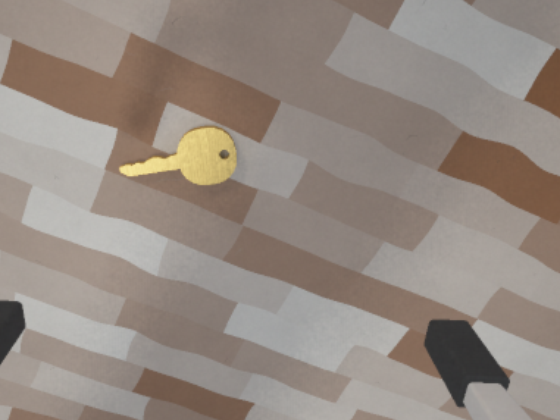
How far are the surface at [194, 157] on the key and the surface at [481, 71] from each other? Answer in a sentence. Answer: A string stretched from the surface at [194, 157] on the key to the surface at [481, 71] would measure 11.1 cm.
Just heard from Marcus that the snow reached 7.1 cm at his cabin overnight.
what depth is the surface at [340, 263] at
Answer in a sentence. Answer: Seen from the camera, the surface at [340, 263] lies at a depth of 22.7 cm.
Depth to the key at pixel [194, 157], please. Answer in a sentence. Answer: The camera is separated from the key at pixel [194, 157] by 19.7 cm.
